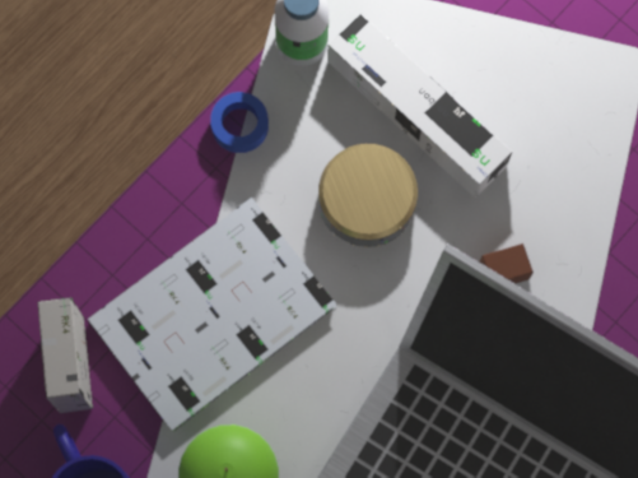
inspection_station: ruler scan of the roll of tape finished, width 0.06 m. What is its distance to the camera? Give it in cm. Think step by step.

Real span = 6.0 cm (your figure)
Edge pixels: (210, 122), (268, 122)
Apparent span = 268 - 210 = 58 px
Focal length ≈ 1740 px
Distance = focal length × real span / apparent span = 1740 × 6.0 / 58 = 180.0 cm
